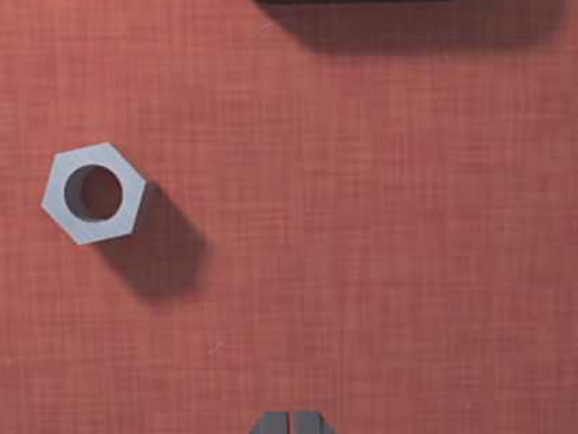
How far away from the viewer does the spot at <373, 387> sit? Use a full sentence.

The spot at <373, 387> has a depth from the camera of 0.273 m.

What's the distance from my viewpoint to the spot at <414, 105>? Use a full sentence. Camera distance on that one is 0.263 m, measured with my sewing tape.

The camera sees the spot at <414, 105> at a depth of 0.263 m.

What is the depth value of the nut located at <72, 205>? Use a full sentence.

The camera depth at the nut located at <72, 205> is 0.252 m.

